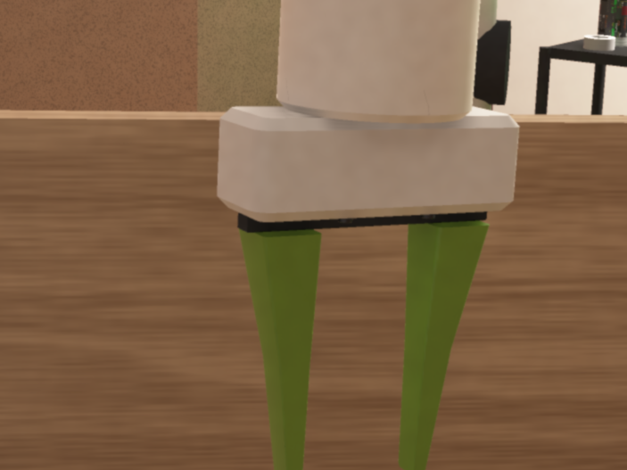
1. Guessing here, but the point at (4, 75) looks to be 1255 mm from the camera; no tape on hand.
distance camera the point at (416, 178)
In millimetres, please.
About 497 mm.
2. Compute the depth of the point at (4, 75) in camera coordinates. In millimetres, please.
About 1051 mm.
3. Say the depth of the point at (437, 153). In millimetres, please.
About 499 mm.
